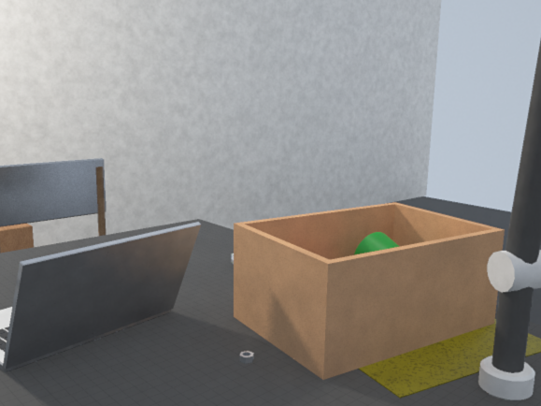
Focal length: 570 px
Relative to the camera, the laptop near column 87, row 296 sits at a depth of 84.5 cm.
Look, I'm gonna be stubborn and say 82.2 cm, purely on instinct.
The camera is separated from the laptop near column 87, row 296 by 84.5 cm.
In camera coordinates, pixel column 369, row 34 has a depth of 510.7 cm.
